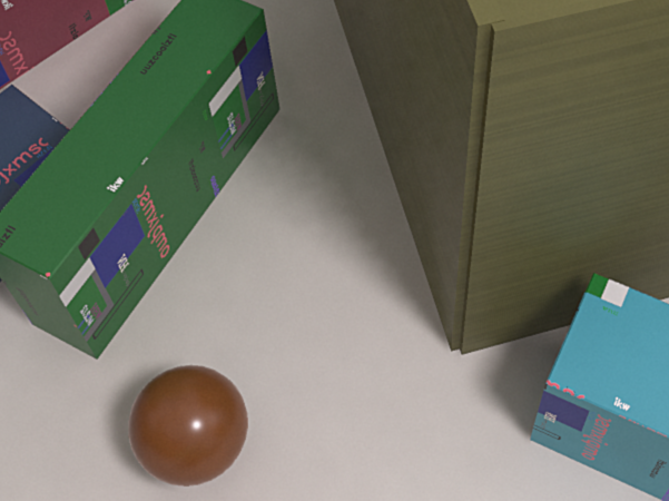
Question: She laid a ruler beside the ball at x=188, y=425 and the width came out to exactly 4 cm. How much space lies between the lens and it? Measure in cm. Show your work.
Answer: Actual span = 4.0 cm (given)
Edges: (129, 425), (247, 425)
Apparent span = 247 - 129 = 118 px
Focal length ~ 1090 px
Distance = focal length * actual span / apparent span = 1090 * 4.0 / 118 = 36.9 cm
